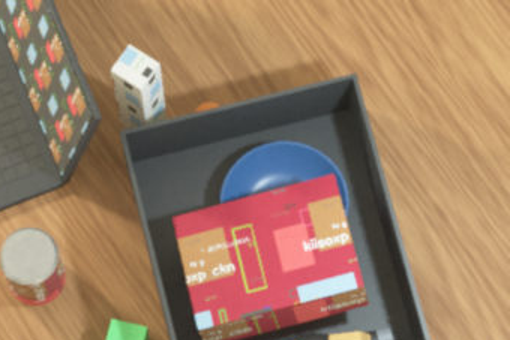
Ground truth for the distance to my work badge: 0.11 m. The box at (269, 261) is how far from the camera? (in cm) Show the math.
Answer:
Physical span ≈ 20.1 cm
Edges: (188, 282), (349, 239)
Span in the image = √((349 - 188)² + (282 - 239)²) = 167 px
Focal length ≈ 2350 px
Depth = focal length × physical span / span in the image = 2350 × 20.1 / 167 = 282.8 cm
